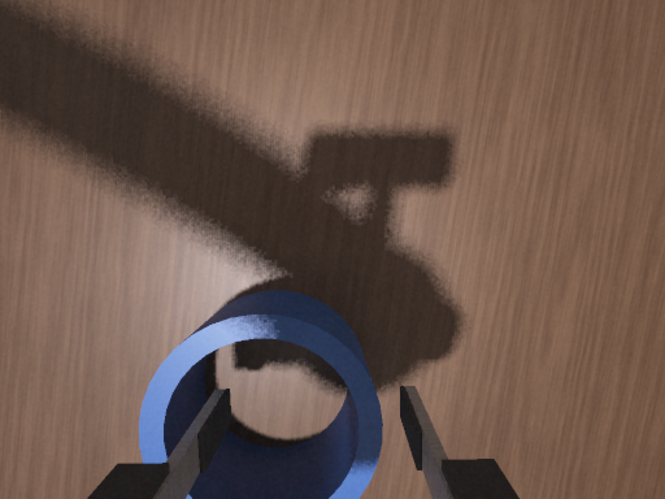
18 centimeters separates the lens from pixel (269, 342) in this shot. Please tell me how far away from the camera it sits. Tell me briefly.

The depth of pixel (269, 342) is 18 centimeters.

